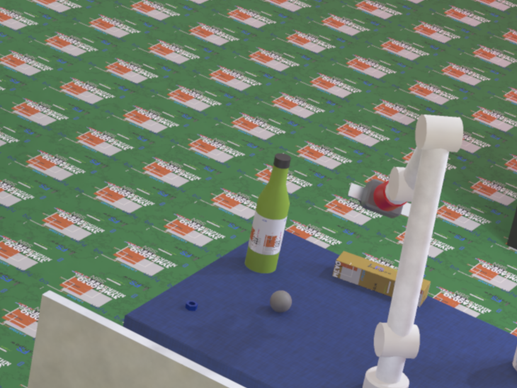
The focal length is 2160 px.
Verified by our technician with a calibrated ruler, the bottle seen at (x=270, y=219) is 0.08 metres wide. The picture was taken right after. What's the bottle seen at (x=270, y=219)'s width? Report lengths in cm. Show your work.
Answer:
Physical span ≈ 8.0 cm (from the question)
So the width is 8.0 cm.
